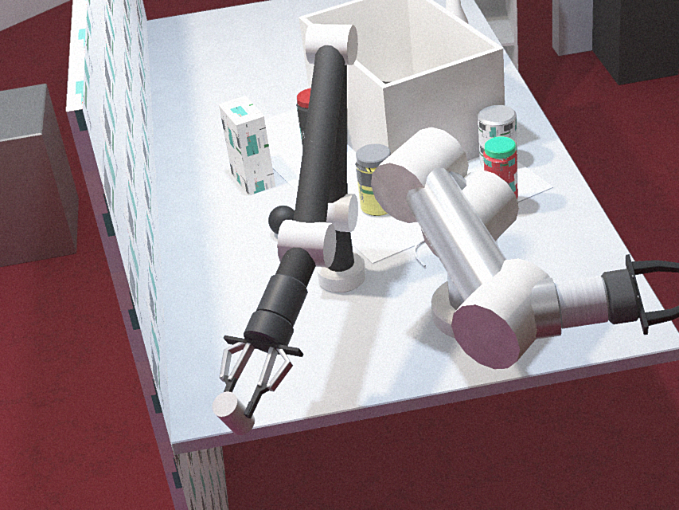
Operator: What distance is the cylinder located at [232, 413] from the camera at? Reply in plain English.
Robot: Relative to the camera, the cylinder located at [232, 413] sits at a depth of 163 cm.
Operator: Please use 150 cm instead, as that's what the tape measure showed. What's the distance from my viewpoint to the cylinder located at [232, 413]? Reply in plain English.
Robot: Along the camera's viewing axis, the cylinder located at [232, 413] is 150 cm out.
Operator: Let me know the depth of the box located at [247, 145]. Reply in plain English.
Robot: The range from the camera to the box located at [247, 145] is 214 cm.
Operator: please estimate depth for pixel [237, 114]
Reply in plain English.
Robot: Pixel [237, 114] has a depth from the camera of 214 cm.
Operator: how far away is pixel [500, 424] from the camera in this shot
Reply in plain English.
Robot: The distance from the camera to pixel [500, 424] is 280 cm.
